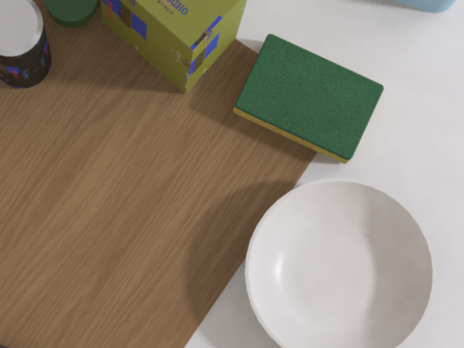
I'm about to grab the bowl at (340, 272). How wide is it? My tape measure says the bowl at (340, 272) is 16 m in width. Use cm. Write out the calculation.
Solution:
16 m can't be right, so I'll go by the picture.
Distance ≈ 123.3 cm
Endpoints: (273, 205), (408, 340)
Apparent span = √((408 − 273)² + (340 − 205)²) = 191 px
Focal length ≈ 1440 px
True span = distance × apparent span ÷ focal length = 123.3 × 191 ÷ 1440 = 16.4 cm
